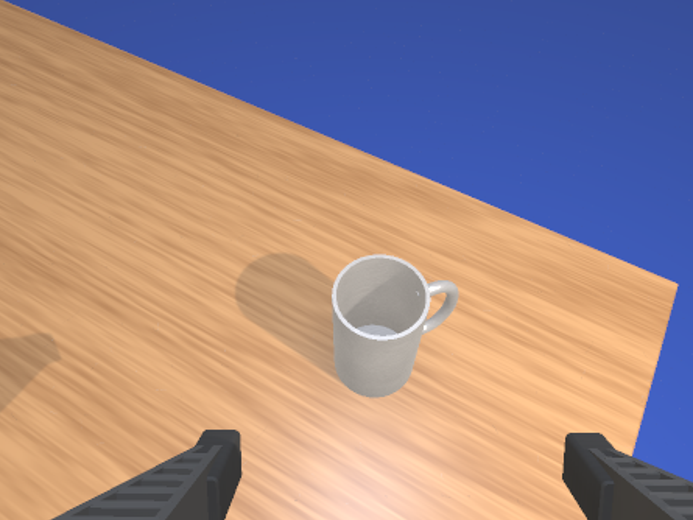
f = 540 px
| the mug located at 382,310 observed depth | 46.6 cm |
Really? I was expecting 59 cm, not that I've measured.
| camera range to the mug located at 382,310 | 46.6 cm |
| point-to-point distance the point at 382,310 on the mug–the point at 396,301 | 2.6 cm |
